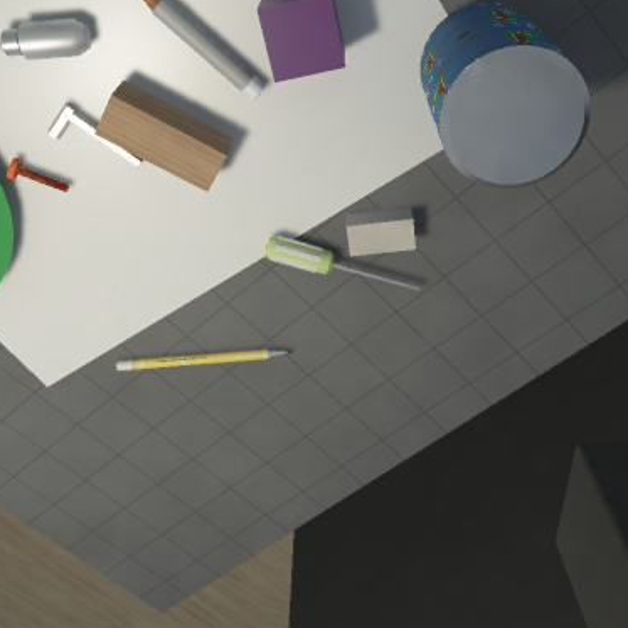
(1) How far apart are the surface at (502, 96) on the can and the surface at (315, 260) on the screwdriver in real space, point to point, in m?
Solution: 0.194
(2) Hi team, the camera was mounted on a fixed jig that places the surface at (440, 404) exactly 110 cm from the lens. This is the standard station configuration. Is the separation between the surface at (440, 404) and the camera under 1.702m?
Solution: Yes
